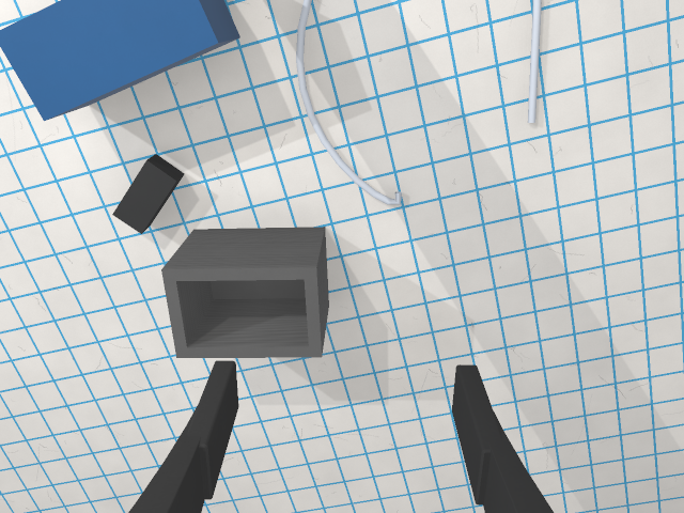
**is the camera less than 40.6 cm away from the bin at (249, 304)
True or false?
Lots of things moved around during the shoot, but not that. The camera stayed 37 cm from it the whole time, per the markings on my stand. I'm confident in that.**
True.

